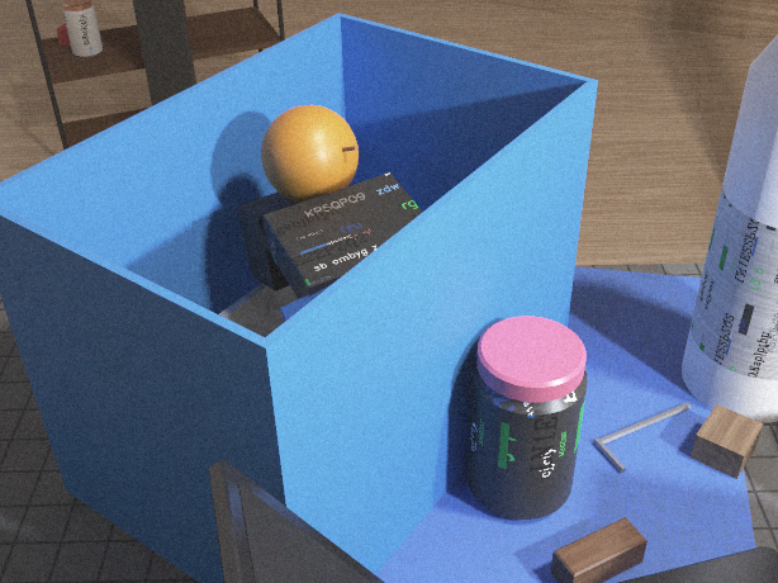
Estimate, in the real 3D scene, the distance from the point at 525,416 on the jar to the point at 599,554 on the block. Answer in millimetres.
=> 92 millimetres
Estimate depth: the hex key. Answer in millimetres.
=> 630 millimetres
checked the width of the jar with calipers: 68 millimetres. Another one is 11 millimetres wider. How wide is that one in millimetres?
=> 79 millimetres
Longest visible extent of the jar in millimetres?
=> 134 millimetres
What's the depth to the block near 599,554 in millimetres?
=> 573 millimetres
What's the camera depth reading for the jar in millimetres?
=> 560 millimetres
